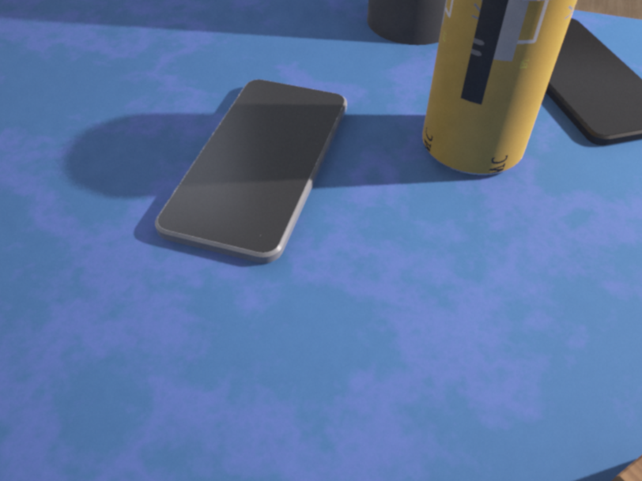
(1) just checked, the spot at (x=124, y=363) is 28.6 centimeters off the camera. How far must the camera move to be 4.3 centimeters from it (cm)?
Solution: That comes to 24.3 centimeters.
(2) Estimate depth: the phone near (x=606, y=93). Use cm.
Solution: The depth is 42.3 centimeters.
